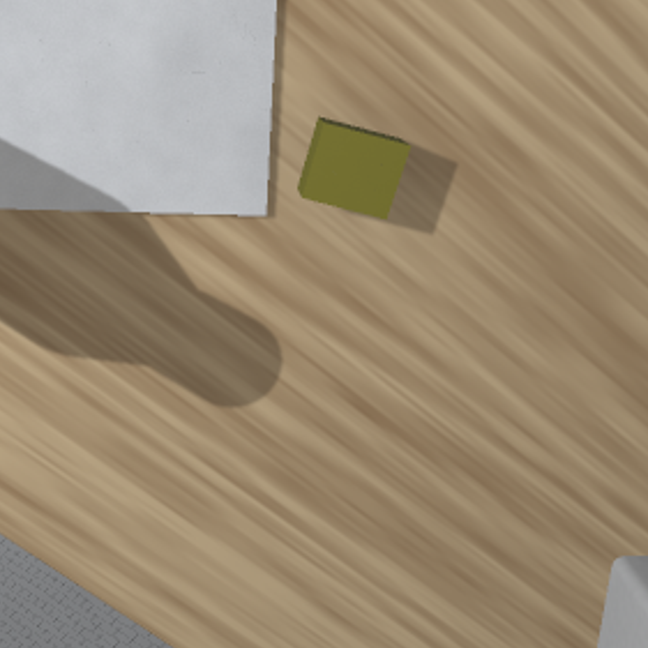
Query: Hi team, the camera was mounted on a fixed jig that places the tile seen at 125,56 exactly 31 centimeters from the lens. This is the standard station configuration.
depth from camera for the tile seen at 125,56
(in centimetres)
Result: 31 cm
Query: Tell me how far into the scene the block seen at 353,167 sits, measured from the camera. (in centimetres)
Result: about 31.9 cm
